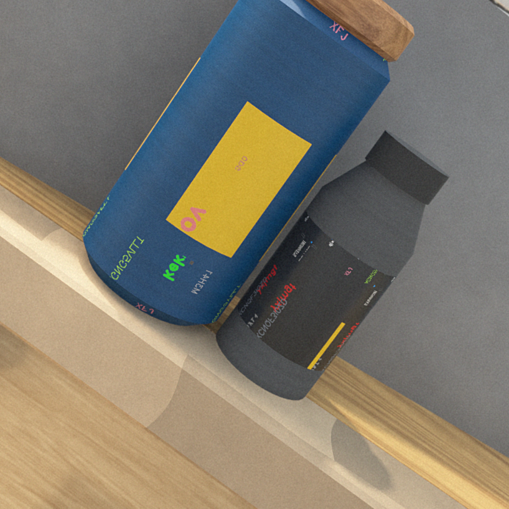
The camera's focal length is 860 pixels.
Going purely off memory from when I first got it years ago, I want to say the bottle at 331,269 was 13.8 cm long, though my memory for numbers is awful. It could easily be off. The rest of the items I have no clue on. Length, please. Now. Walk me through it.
Distance from the camera ~ 31.5 cm
Edges: (249, 380), (418, 151)
Span in the image = sqrt((418 - 249)**2 + (380 - 151)**2) = 285 px
Actual span = distance from the camera * span in the image / focal length = 31.5 * 285 / 860 = 10.4 cm
